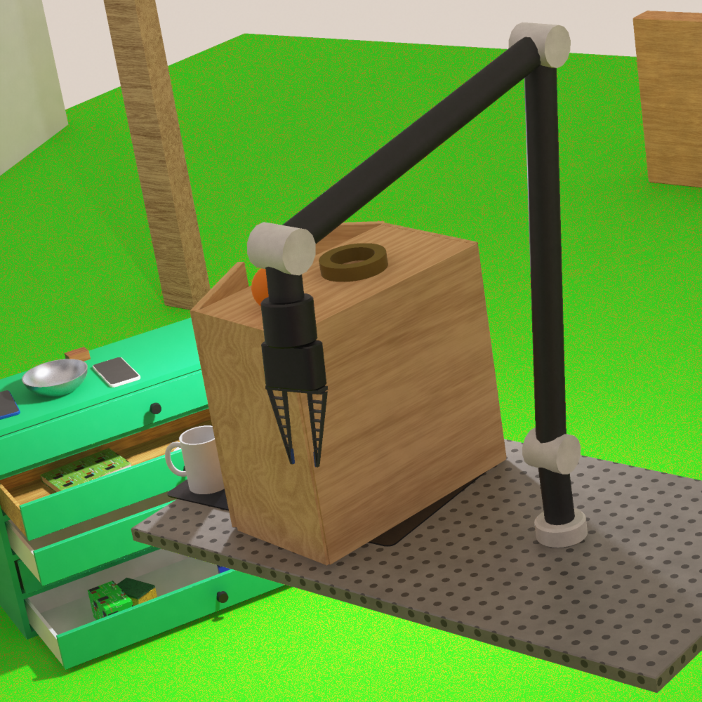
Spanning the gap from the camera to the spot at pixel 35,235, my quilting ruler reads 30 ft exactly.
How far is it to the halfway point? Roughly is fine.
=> 15 ft
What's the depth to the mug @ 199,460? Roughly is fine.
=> 15 ft
